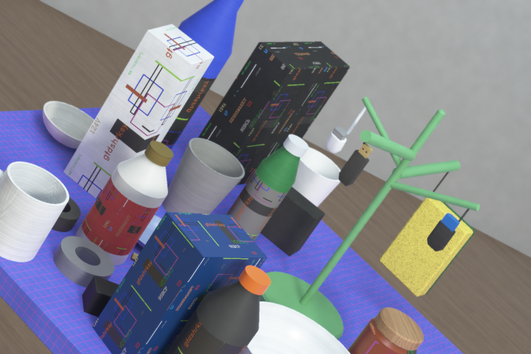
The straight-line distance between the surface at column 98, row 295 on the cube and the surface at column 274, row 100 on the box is 0.49 m.
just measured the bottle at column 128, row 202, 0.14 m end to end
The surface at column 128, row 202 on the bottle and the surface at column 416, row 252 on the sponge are 0.45 m apart.
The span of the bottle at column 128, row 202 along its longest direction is 0.14 m.
